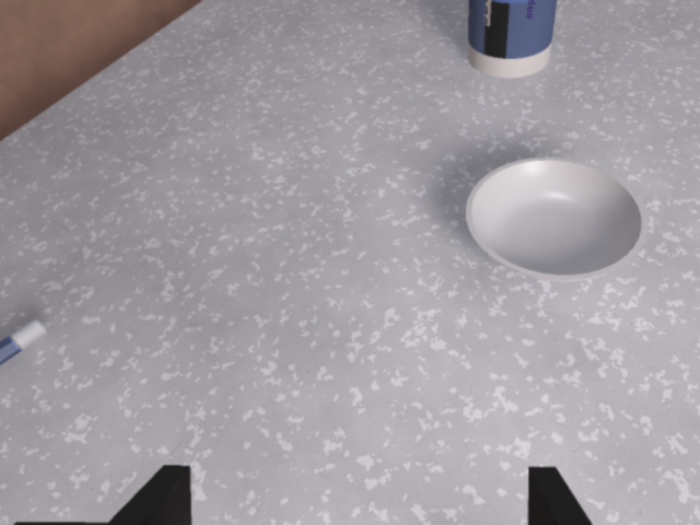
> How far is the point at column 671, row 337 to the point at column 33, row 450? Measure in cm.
29.3
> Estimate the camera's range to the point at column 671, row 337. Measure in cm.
27.7
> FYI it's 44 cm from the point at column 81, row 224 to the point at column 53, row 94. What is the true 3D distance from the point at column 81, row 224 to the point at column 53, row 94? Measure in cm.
44
